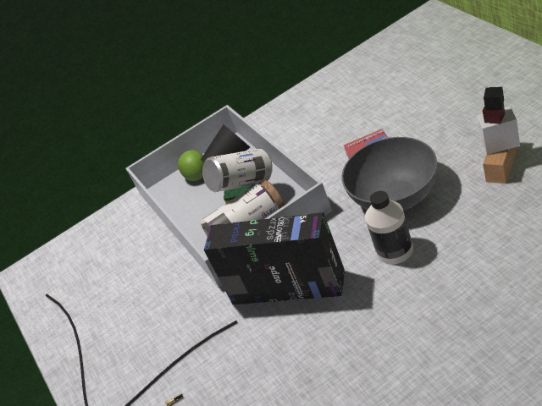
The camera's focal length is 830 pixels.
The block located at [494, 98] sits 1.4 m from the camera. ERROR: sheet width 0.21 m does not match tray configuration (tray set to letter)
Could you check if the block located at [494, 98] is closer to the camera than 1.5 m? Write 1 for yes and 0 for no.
1

